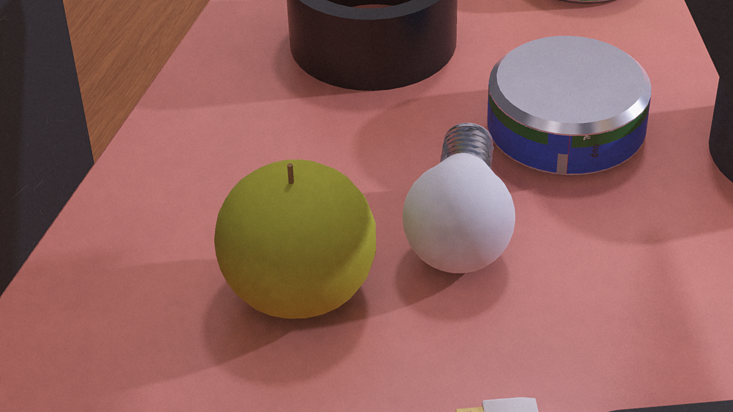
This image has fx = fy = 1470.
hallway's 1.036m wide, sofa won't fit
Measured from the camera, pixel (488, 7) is 0.883m away.
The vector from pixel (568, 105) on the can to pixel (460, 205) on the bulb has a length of 0.11m.
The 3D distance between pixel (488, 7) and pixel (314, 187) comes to 0.269m.
